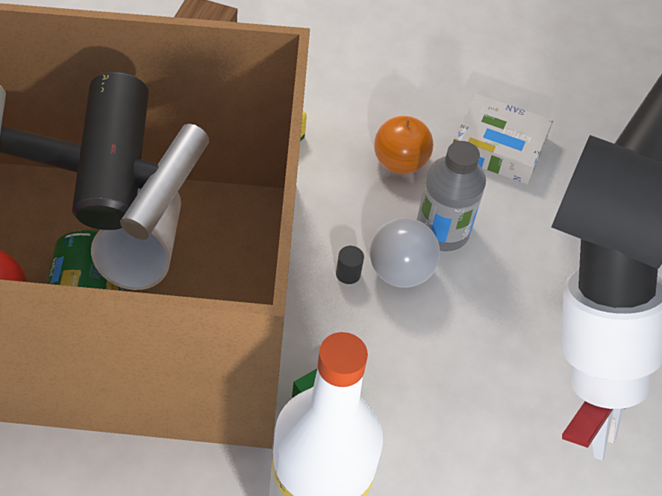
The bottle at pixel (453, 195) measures 55 mm across.
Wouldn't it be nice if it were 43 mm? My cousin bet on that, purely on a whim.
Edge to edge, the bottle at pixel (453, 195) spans 55 mm.
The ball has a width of 64 mm.
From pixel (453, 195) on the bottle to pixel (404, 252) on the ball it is 71 mm.
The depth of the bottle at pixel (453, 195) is 1032 mm.
